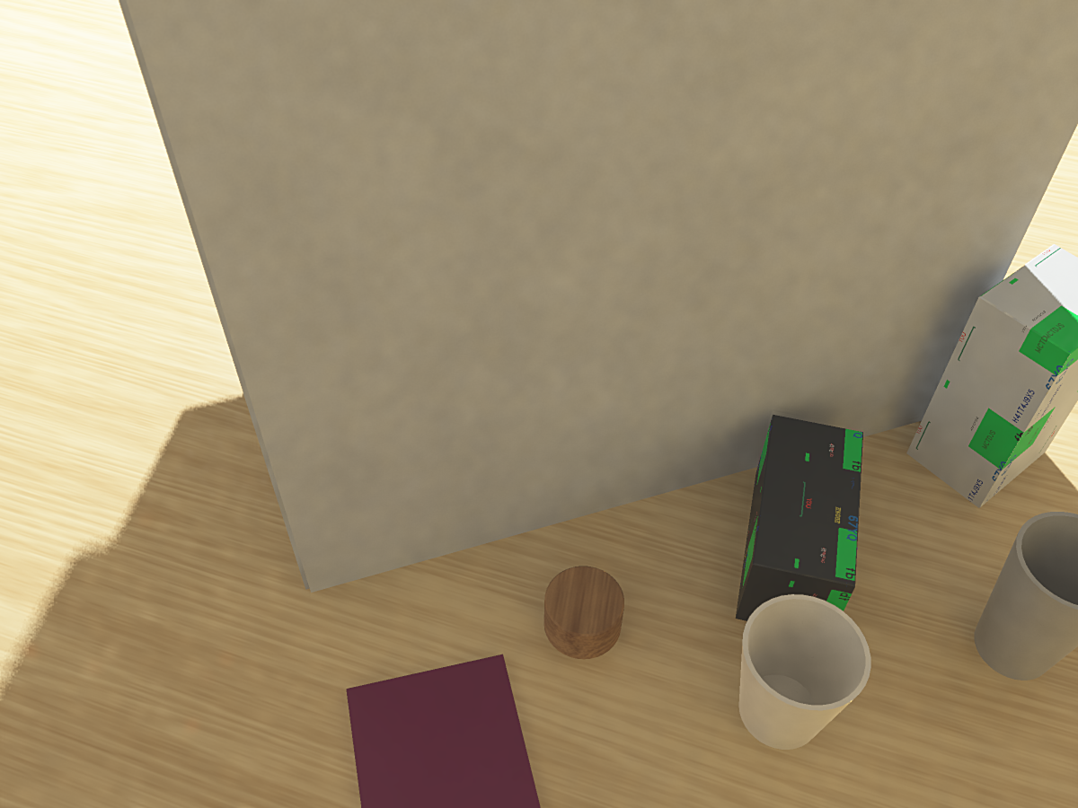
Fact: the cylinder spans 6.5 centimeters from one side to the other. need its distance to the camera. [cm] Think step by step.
Actual size ≈ 6.5 cm, as given
Endpoints: (545, 611), (623, 613)
Size in the image = √((623 − 545)² + (613 − 611)²) = 78 px
Focal length ≈ 990 px
Depth = focal length × actual size / size in the image = 990 × 6.5 / 78 = 82.5 cm
